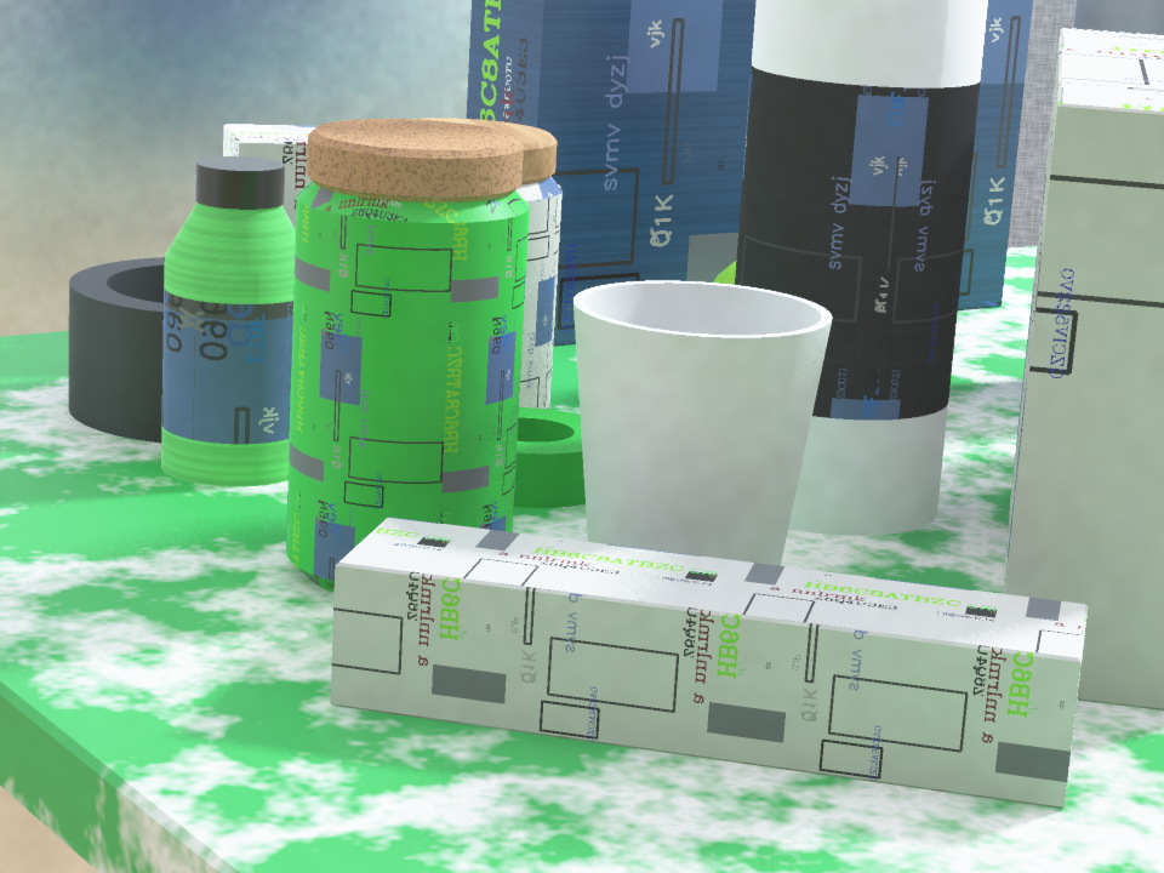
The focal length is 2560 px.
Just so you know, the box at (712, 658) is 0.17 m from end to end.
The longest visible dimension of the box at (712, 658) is 0.17 m.
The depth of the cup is 0.63 m.
